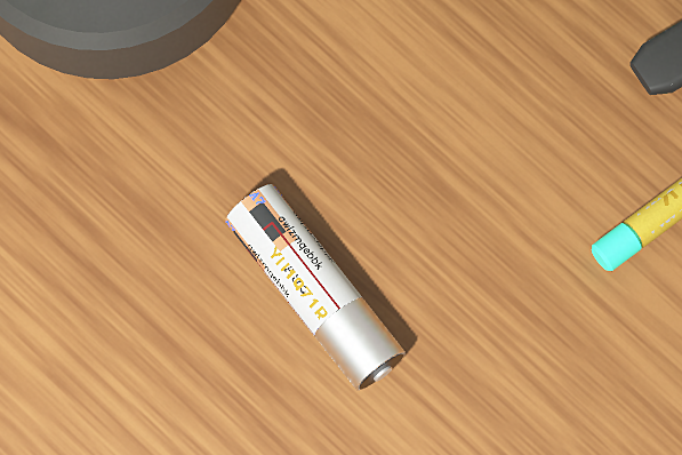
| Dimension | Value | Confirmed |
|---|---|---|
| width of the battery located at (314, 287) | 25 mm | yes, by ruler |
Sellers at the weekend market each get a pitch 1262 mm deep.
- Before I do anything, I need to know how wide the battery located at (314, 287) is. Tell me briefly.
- 25 mm
